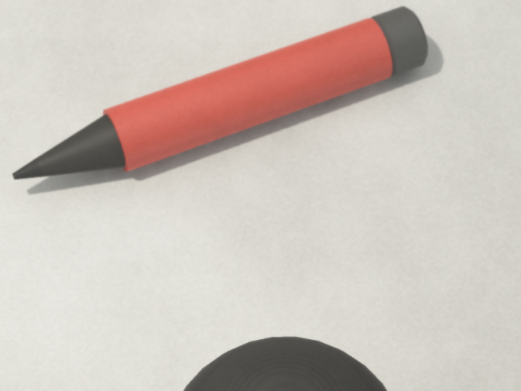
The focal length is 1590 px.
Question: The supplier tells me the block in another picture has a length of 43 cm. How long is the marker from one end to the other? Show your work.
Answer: Distance ≈ 31.0 cm
Edge pixels: (13, 176), (423, 30)
Span in the image = √((423 − 13)² + (176 − 30)²) = 435 px
Physical span = distance × span in the image ÷ focal length = 31.0 × 435 ÷ 1590 = 8.5 cm
